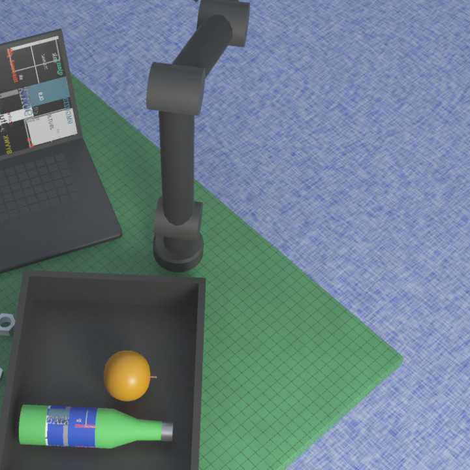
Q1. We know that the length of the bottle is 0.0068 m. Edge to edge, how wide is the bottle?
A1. 0.06 m

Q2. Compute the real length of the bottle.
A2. That 0.0068 m doesn't fit this picture. I'd estimate 0.23 m.

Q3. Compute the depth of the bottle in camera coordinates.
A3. 1.62 m

